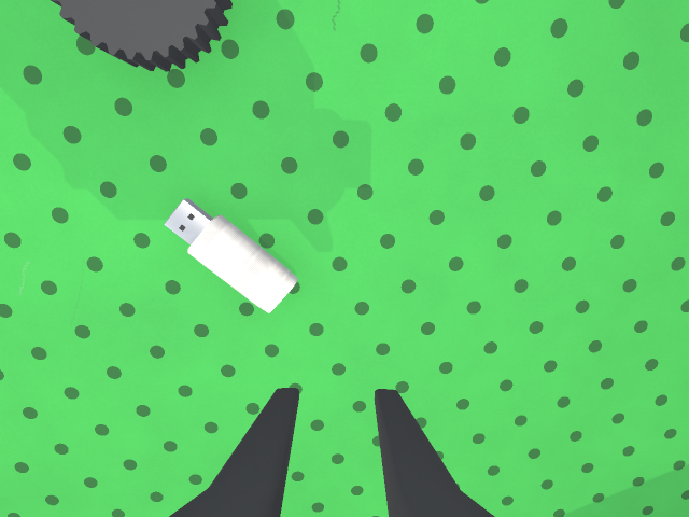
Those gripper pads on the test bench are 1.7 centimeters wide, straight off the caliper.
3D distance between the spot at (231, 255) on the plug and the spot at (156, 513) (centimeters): 14
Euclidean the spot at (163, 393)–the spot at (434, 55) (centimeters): 17
